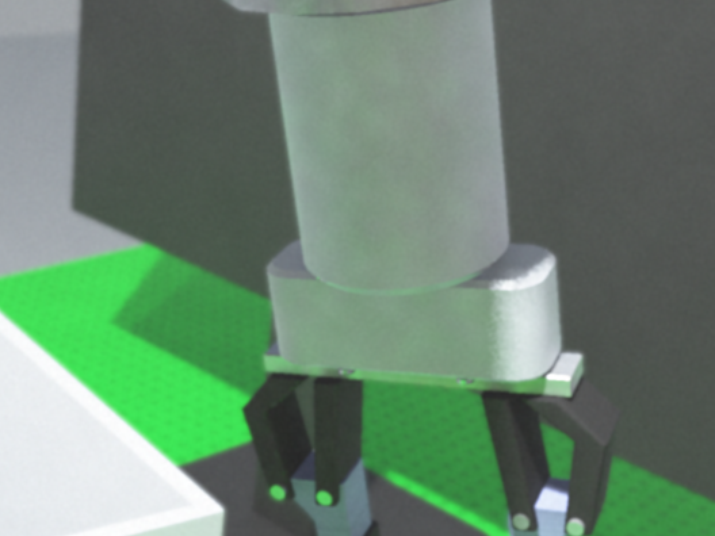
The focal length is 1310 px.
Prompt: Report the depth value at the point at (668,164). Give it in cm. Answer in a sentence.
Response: I'd estimate 67.1 centimetres.

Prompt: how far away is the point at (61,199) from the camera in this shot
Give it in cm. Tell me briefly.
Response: Approximately 367.8 centimetres.

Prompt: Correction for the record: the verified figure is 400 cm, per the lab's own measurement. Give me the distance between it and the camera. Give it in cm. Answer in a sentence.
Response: The camera is 400 centimetres from the point at (61,199).

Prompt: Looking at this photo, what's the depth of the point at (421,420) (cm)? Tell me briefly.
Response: 119.2 centimetres.

